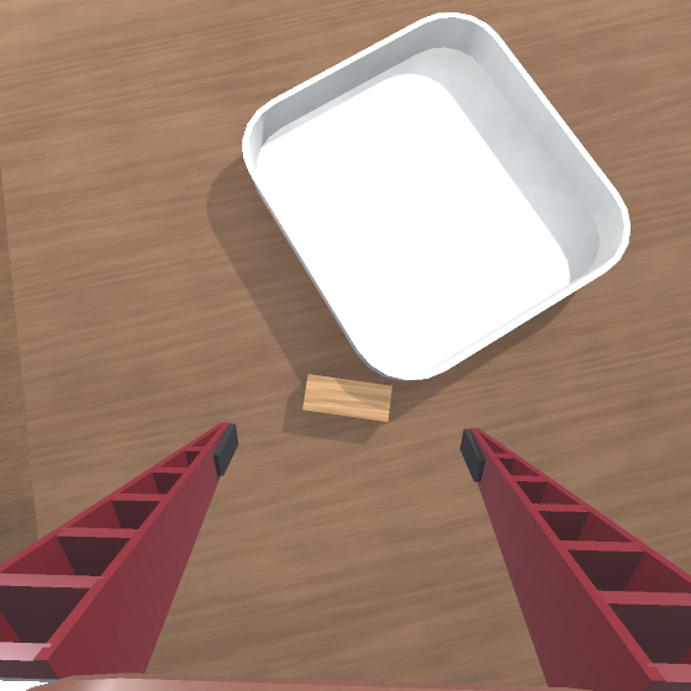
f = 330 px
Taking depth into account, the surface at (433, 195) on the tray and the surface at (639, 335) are 0.183 meters apart.
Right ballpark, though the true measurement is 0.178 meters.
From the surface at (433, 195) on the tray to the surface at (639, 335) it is 0.178 meters.
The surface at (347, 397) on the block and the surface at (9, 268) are 1.567 meters apart.
